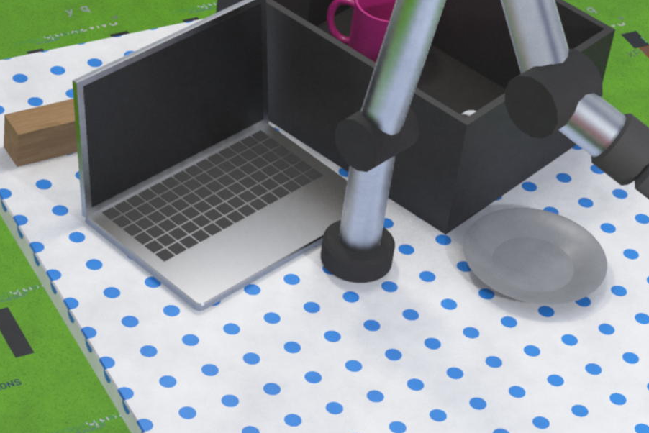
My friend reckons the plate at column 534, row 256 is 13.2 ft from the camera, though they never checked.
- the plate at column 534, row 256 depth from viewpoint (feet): 9
